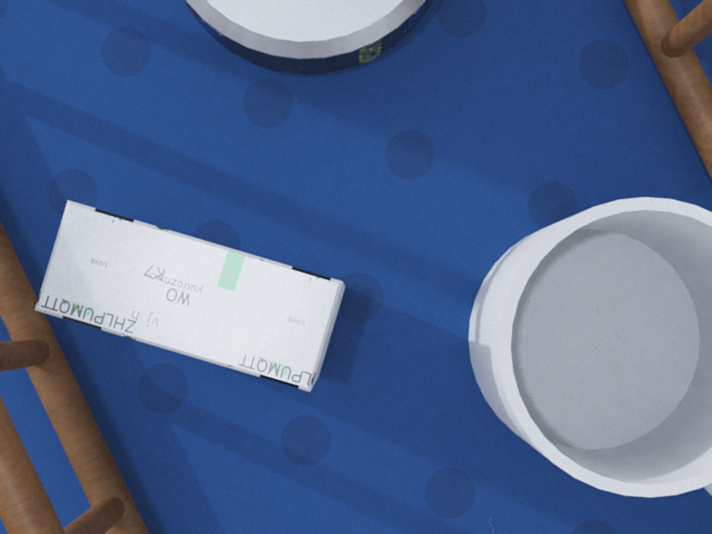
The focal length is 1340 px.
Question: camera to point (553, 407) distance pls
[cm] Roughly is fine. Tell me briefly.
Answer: I'd estimate 40 centimetres.

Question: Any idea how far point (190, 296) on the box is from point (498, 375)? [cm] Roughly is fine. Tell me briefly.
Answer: It comes to 8 centimetres.

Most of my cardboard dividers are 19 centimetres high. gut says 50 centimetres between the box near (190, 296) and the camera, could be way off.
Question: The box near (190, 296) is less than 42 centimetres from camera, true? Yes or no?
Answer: Yes.

